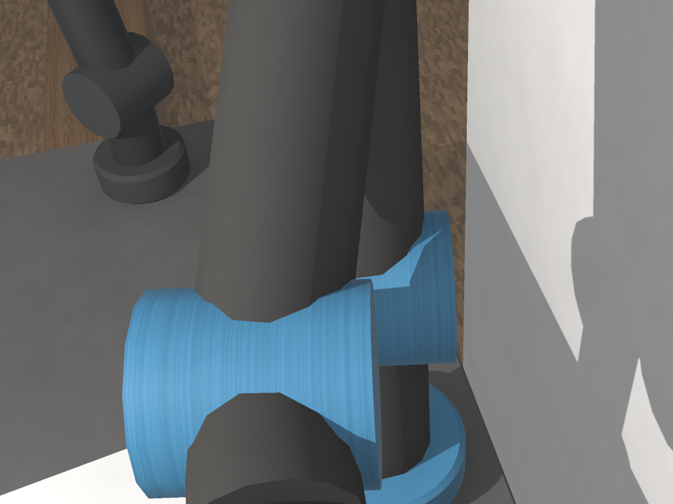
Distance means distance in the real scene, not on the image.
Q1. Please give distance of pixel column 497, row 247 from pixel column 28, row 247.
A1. 50.1 cm

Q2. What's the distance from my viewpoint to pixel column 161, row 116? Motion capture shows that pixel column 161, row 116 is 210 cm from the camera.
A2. According to the information above, 210 cm.

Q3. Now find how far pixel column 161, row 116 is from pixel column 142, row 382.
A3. Straight line: 177.1 cm.

